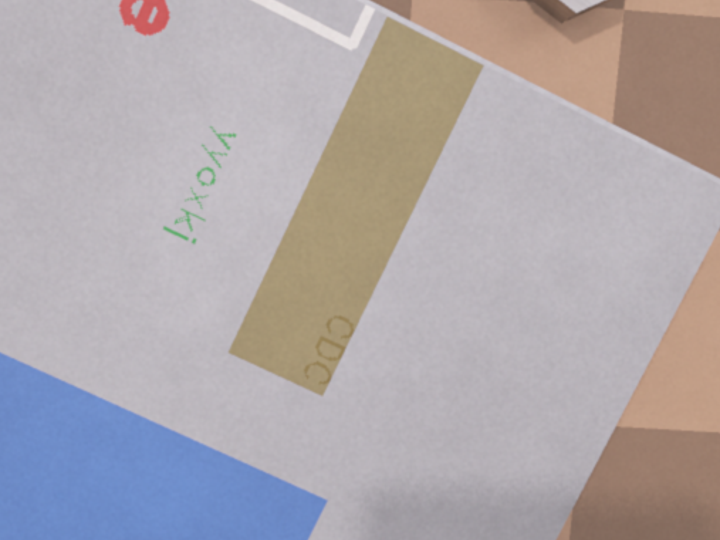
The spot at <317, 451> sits 12 cm from the camera.
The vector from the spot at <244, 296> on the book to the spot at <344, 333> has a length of 1.6 cm.
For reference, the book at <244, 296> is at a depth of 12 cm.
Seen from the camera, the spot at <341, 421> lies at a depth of 12.3 cm.
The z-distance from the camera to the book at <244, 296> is 12 cm.
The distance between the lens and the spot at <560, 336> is 12.3 cm.
